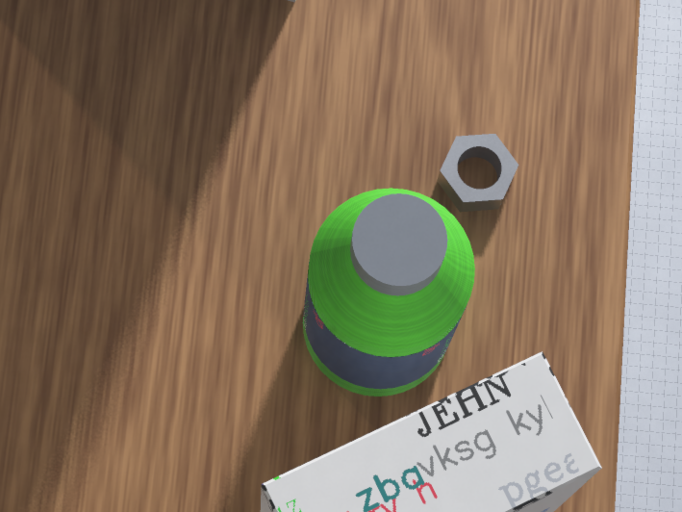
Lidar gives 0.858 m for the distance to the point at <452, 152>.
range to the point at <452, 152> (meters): 0.858
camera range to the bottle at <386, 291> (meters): 0.728
